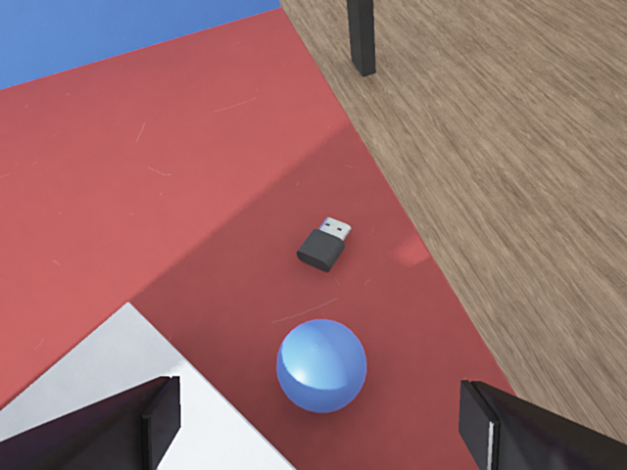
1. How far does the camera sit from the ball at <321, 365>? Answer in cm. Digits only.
18.5
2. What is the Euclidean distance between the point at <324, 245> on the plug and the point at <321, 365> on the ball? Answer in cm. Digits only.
8.5
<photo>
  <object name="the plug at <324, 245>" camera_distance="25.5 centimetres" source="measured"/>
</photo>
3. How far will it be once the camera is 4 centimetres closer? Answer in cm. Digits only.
21.5
